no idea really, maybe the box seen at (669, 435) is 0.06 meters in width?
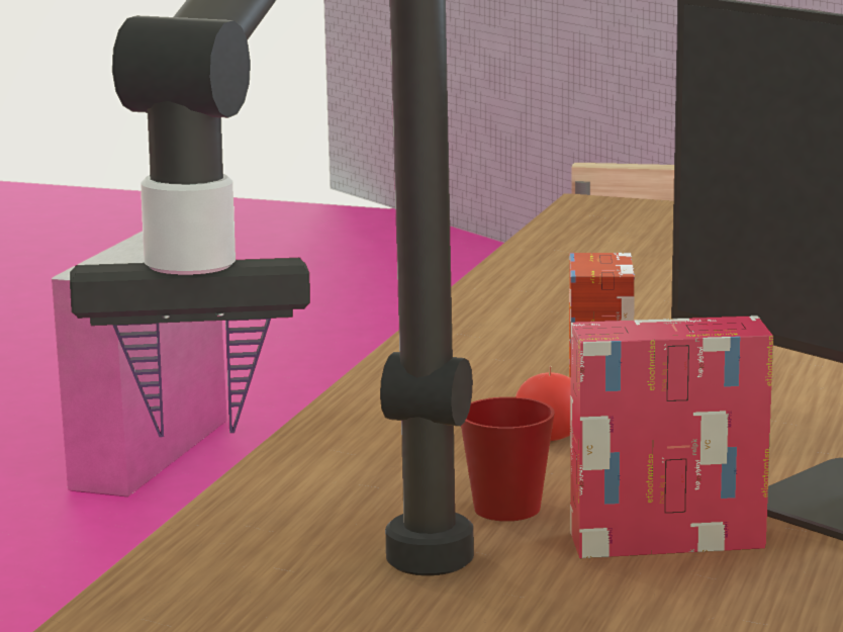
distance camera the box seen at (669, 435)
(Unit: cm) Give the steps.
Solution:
Physical size ~ 18.0 cm
Edge pixels: (571, 437), (769, 437)
Size in the image = 769 - 571 = 198 px
Focal length ~ 2040 px
Distance = focal length * physical size / size in the image = 2040 * 18.0 / 198 = 185.5 cm
